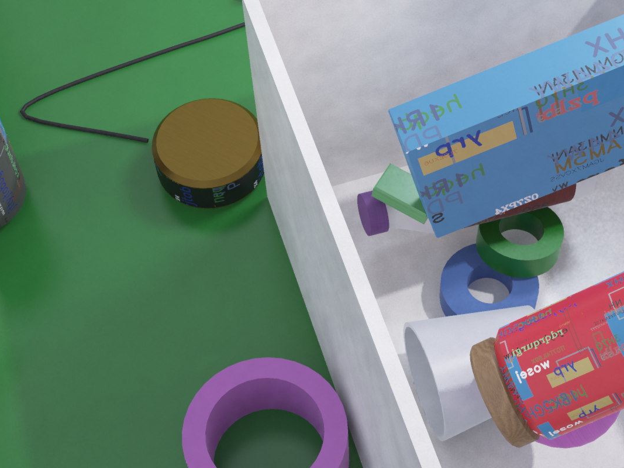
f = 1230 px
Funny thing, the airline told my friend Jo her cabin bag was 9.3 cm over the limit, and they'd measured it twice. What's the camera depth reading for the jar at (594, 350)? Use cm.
~64.1 cm.
